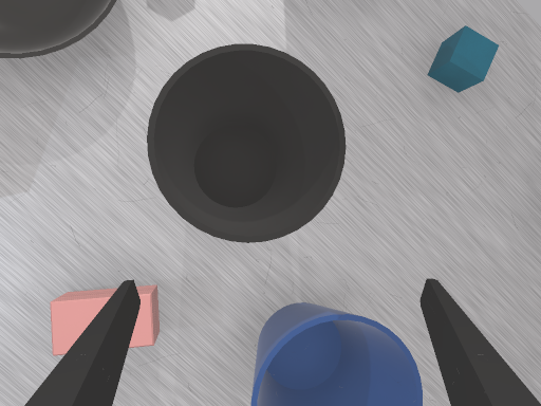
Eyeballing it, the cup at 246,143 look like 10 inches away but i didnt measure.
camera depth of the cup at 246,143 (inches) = 11
